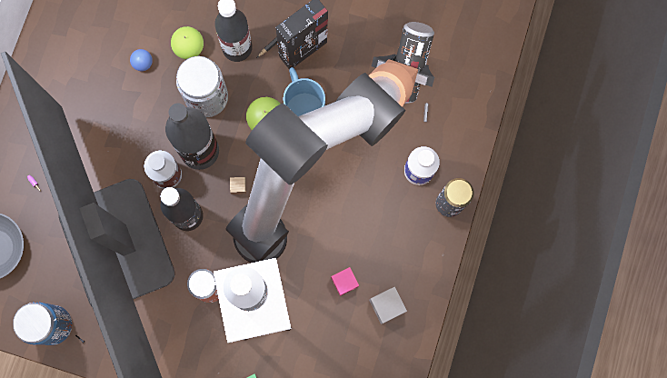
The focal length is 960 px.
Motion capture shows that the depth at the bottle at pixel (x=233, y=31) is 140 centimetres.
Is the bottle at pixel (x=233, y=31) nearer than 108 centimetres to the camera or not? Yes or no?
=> no
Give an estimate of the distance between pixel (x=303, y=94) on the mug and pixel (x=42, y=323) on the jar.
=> 52 centimetres
